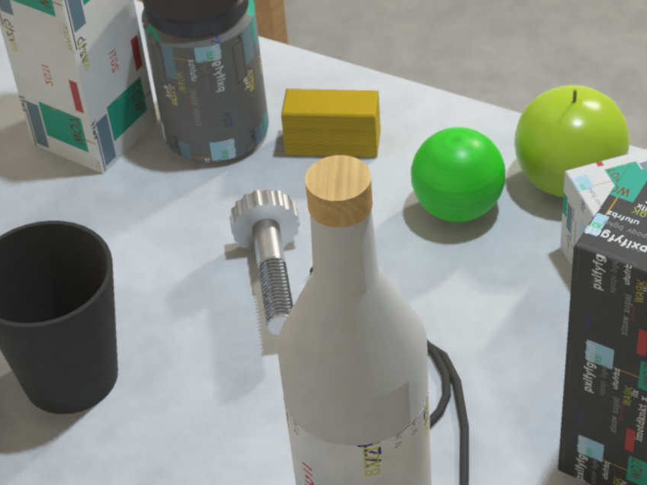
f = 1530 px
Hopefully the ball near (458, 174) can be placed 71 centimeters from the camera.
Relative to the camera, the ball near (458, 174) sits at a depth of 104 centimeters.
